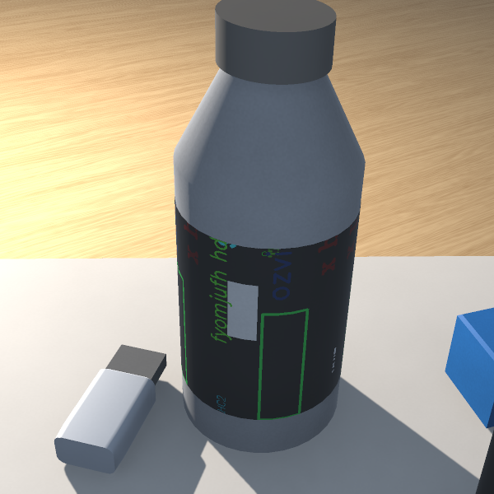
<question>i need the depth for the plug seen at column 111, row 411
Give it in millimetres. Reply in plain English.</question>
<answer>The distance between the lens and the plug seen at column 111, row 411 is 240mm.</answer>
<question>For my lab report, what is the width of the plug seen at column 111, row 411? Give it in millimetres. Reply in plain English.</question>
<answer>Measured across, the plug seen at column 111, row 411 comes to 20mm.</answer>
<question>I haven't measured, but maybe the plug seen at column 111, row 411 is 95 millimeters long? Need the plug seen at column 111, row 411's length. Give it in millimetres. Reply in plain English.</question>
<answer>Along its longest axis, the plug seen at column 111, row 411 measures 45mm.</answer>
